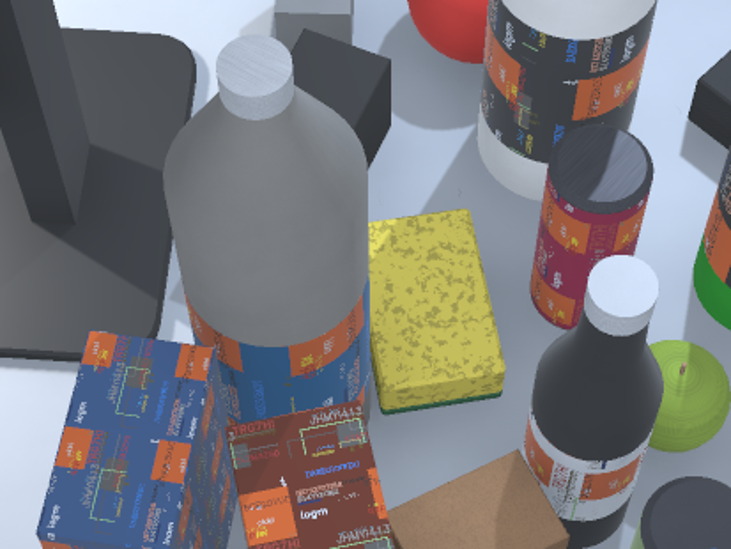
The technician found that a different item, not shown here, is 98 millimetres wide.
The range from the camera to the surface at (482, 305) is 974 millimetres.
